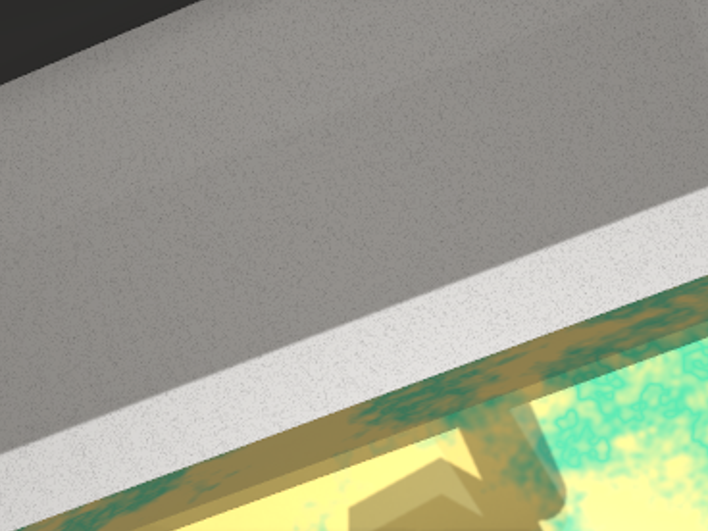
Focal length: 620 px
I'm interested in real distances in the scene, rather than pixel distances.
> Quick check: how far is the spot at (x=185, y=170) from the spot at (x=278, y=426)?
35.2 cm
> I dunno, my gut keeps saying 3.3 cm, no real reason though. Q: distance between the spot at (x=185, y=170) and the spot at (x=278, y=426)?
roughly 35.2 cm
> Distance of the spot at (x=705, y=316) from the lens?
Around 11.4 cm.
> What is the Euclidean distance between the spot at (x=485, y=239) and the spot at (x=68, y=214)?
About 53.3 cm, straight-line.
